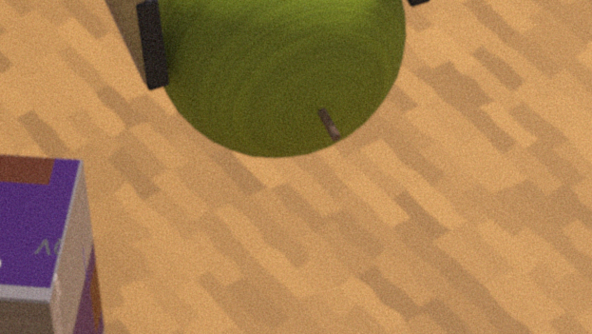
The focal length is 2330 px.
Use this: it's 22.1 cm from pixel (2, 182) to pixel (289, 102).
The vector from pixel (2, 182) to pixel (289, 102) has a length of 22.1 cm.
